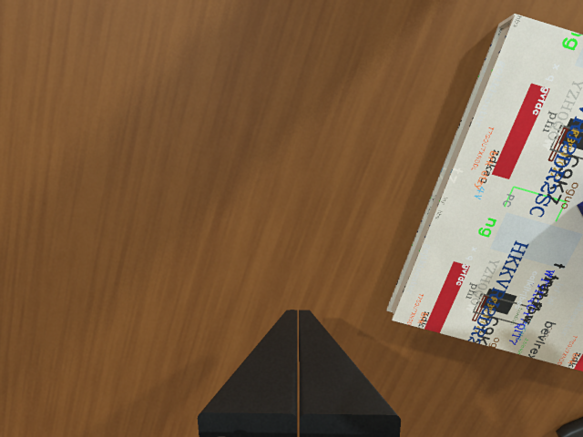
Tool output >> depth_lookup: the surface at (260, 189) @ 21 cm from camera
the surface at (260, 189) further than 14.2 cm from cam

yep

